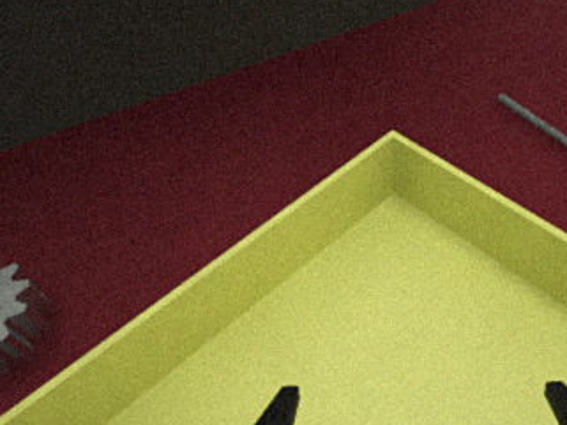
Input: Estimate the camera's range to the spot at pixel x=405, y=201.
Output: 26.7 centimeters
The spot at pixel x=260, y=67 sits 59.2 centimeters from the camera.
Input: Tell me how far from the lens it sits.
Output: 59.2 centimeters
